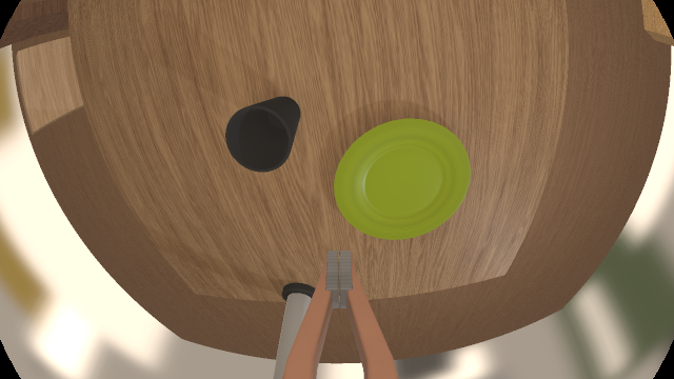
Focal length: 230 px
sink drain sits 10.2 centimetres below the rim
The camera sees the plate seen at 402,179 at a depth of 33.5 centimetres.
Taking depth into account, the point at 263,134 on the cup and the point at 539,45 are 42.9 centimetres apart.
